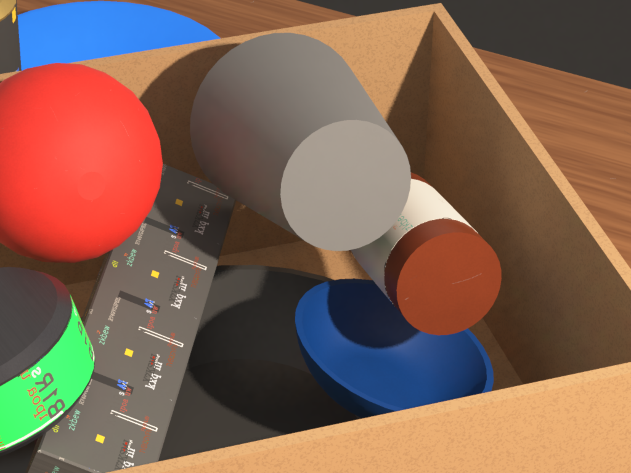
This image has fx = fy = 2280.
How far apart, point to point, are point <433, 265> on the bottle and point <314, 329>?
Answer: 6.4 cm
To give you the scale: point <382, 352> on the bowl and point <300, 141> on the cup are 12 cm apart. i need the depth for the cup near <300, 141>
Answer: 88.7 cm
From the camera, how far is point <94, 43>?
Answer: 120.7 cm
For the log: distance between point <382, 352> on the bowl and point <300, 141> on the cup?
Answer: 12 cm
